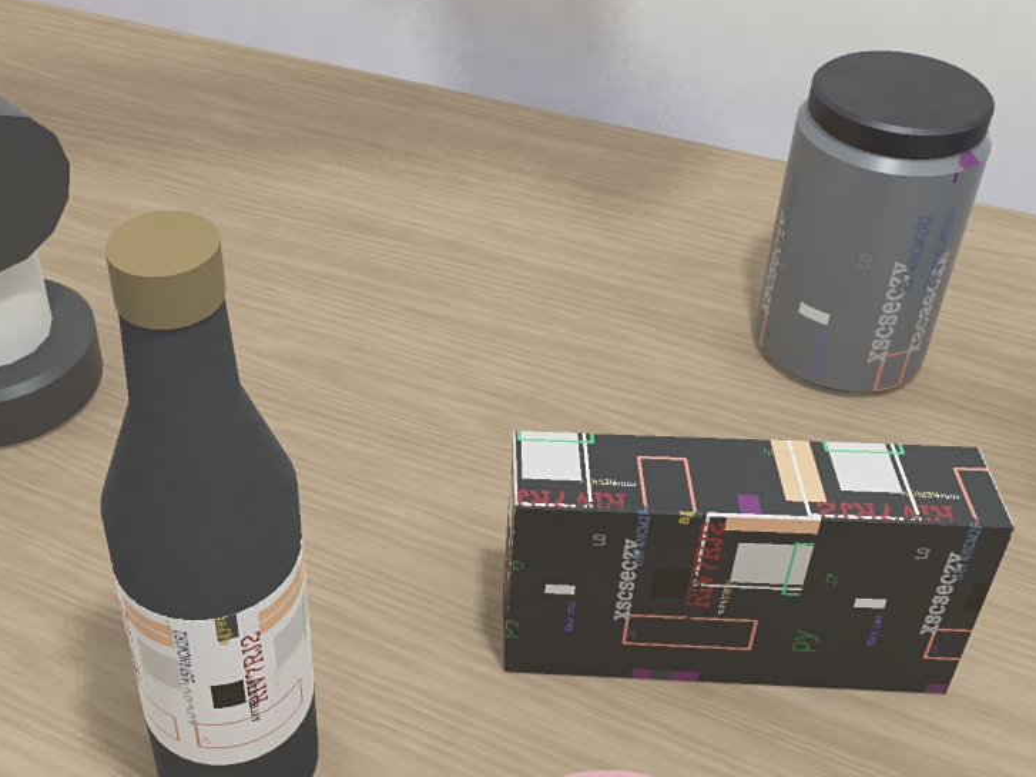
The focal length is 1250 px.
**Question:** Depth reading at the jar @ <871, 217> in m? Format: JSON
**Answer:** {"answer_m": 0.545}

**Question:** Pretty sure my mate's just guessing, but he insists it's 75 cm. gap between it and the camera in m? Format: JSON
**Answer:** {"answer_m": 0.545}

